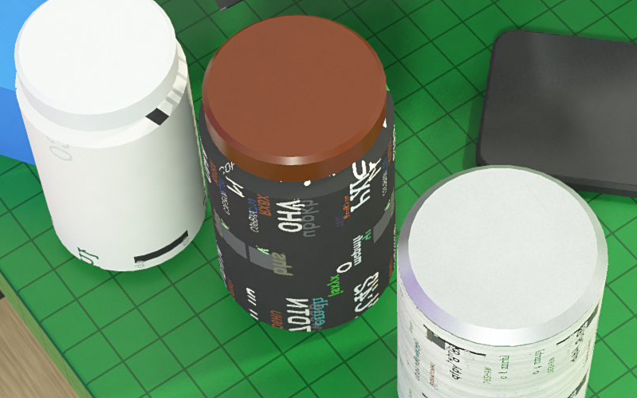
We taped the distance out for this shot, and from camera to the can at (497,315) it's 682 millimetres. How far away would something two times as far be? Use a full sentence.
That comes to 1364 millimetres.

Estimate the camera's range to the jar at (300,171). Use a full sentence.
Measured from the camera, the jar at (300,171) is 707 millimetres away.

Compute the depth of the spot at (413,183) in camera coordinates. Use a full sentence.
The scene depth at the spot at (413,183) is 844 millimetres.

